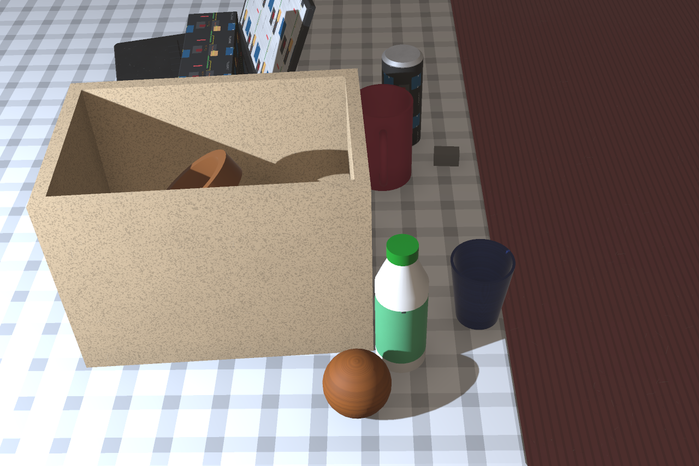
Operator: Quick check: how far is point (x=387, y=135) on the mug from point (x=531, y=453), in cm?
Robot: 75
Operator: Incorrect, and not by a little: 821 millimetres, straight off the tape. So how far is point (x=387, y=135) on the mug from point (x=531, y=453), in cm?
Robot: 82.1
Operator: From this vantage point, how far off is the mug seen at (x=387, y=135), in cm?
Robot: 111.6
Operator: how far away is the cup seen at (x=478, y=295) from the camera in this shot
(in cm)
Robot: 93.6
